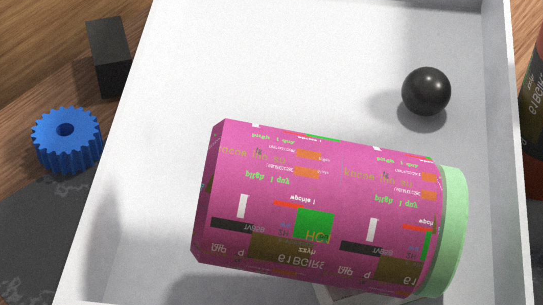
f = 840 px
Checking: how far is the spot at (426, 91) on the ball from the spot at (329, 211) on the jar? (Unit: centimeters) 20.8 centimetres
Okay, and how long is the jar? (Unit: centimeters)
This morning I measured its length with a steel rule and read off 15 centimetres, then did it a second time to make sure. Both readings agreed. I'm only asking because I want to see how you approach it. 15 centimetres
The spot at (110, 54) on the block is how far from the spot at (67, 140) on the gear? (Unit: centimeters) 8.3 centimetres
